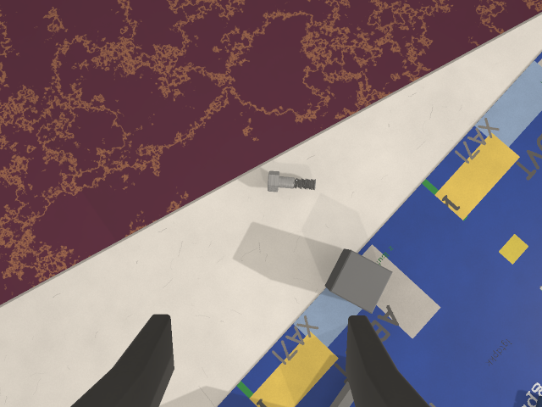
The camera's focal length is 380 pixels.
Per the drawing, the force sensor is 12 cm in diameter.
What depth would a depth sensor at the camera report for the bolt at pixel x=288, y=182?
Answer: 25.4 cm.
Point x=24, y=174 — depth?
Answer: 118.5 cm.
